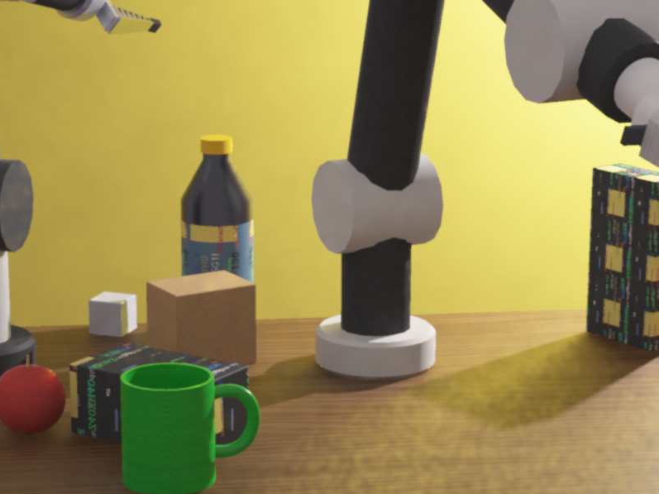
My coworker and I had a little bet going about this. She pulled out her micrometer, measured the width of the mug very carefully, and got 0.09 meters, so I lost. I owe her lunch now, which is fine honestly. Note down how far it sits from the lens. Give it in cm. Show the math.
Actual size = 9.0 cm (as stated)
Edges: (121, 429), (258, 429)
Apparent size = 258 − 121 = 137 px
Focal length ≈ 2120 px
Distance from the camera = focal length × actual size / apparent size = 2120 × 9.0 / 137 = 139.3 cm
